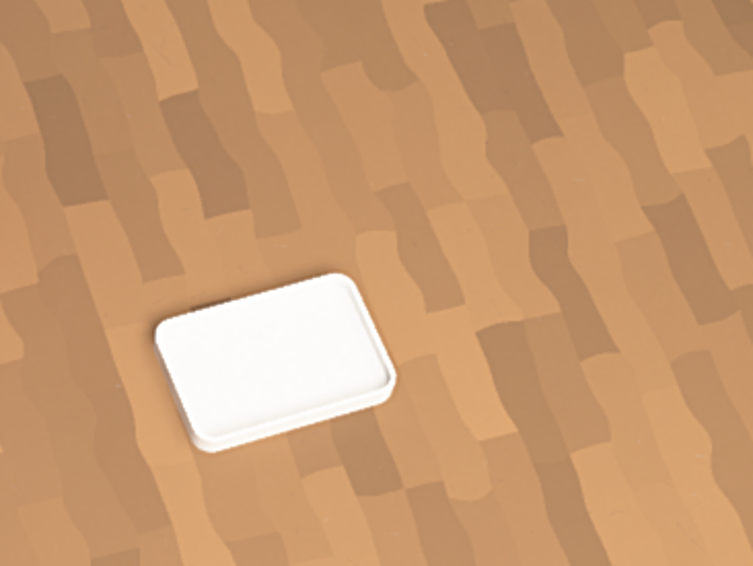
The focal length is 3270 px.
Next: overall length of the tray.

around 0.4 feet

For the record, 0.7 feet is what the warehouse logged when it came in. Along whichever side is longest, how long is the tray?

0.7 feet

